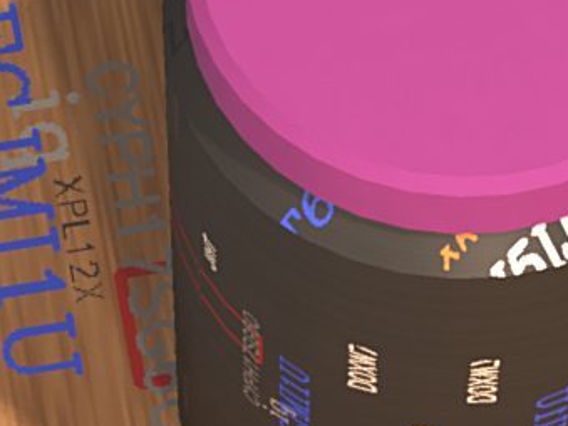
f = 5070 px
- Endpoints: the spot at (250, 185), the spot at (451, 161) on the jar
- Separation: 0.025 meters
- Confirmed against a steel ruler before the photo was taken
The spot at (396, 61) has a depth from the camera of 0.519 meters.
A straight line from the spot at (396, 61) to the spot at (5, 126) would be 0.128 meters long.
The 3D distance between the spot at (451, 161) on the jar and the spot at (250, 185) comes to 0.025 meters.
